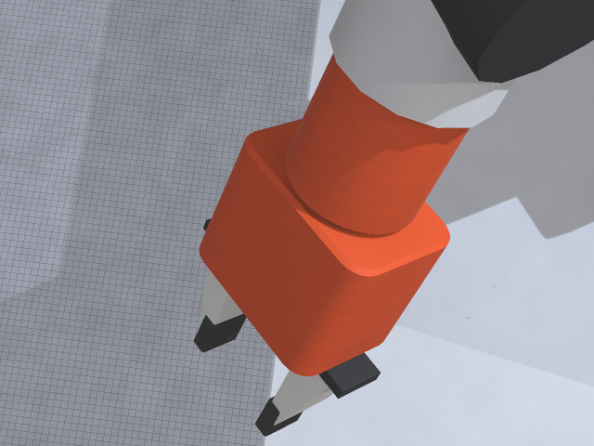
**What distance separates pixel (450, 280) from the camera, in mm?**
About 844 mm.

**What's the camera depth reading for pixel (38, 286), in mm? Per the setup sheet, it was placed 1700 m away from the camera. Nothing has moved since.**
That 1700 m doesn't fit this picture. I'd estimate 1698 mm.

